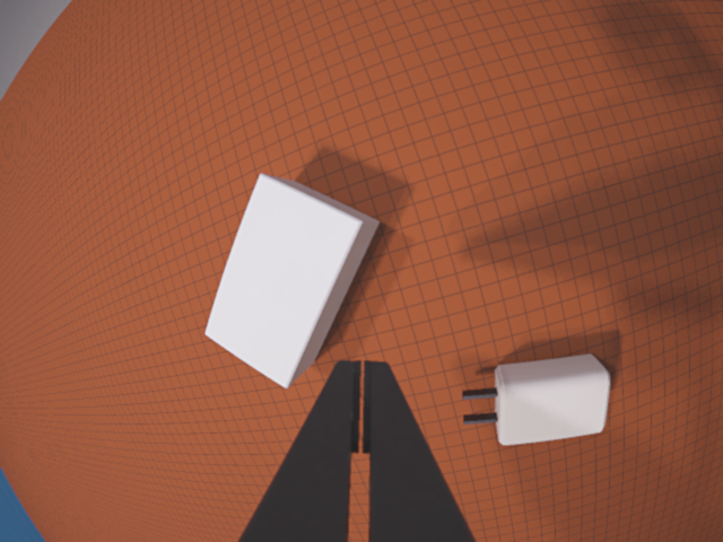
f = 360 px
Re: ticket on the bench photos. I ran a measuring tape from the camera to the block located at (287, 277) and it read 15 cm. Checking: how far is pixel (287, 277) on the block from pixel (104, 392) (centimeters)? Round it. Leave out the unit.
25

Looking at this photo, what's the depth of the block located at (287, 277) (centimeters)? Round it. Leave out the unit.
15

